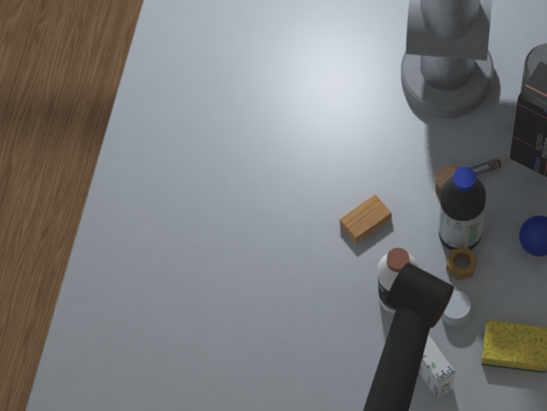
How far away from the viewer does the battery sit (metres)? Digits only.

2.32

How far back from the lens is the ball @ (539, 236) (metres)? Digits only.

2.24

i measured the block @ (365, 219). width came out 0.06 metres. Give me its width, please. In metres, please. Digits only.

0.06

